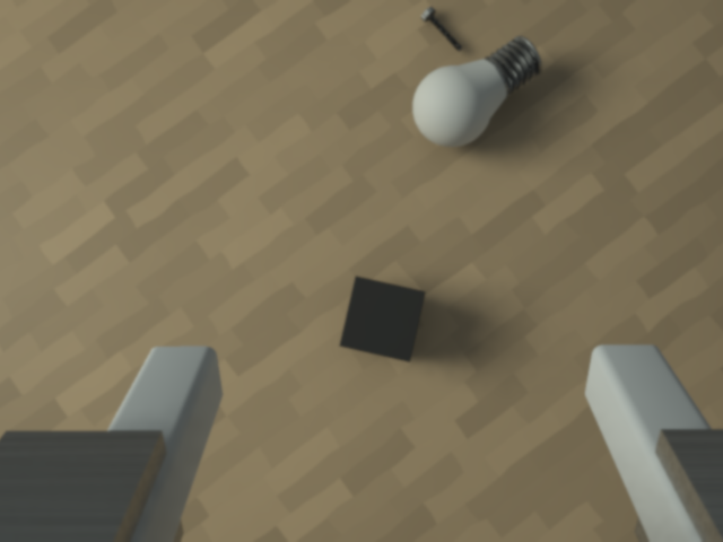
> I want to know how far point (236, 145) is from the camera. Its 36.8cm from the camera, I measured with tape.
Depth: 36.8cm.
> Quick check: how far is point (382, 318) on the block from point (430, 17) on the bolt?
Straight line: 17.7cm.
